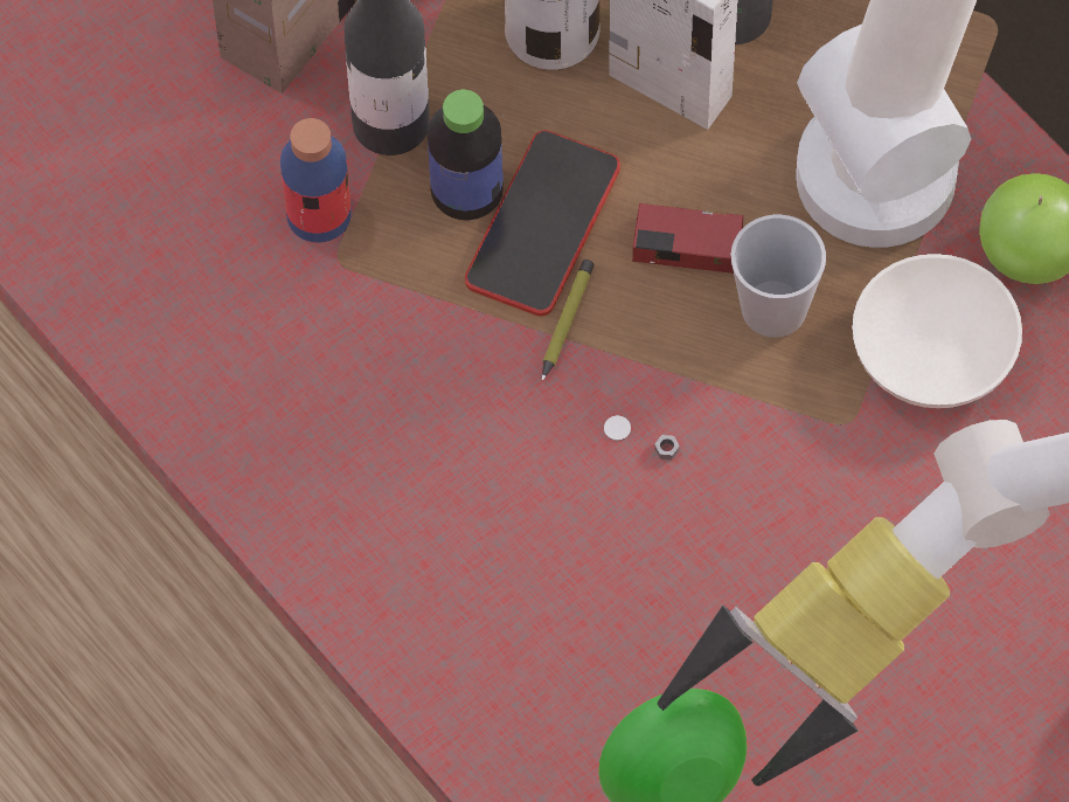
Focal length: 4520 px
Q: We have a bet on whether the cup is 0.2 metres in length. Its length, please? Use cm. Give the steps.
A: Depth ~ 338.3 cm
Edges: (778, 215), (778, 337)
Apparent size = 337 - 215 = 122 px
Actual size = depth * apparent size / focal length = 338.3 * 122 / 4520 = 9.1 cm
